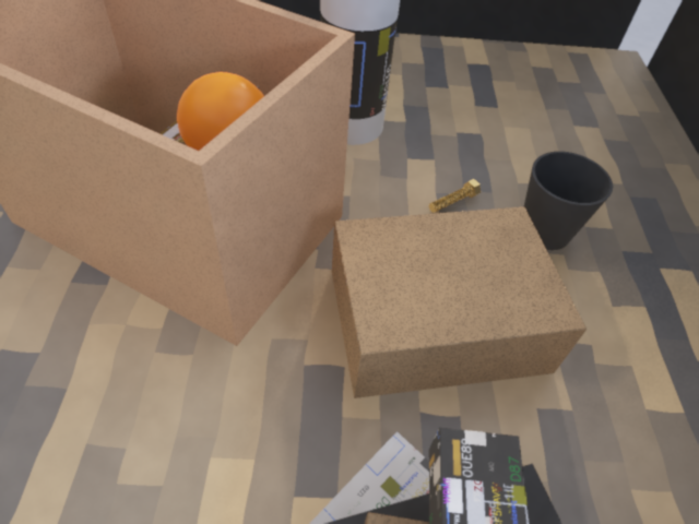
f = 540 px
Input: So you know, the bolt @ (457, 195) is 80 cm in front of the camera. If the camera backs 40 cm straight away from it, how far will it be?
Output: That would be 120 cm.
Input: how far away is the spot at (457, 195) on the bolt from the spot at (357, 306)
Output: 31.6 cm
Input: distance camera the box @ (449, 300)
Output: 57.5 cm.
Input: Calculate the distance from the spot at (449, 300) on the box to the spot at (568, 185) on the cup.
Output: It comes to 31.7 cm.
